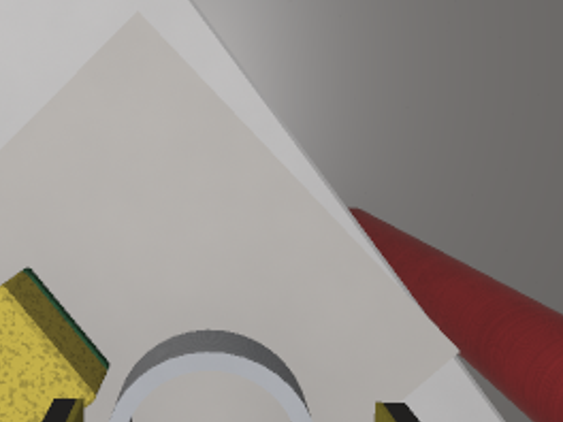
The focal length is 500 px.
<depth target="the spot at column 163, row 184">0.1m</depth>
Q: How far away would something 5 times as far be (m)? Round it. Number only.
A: 0.5
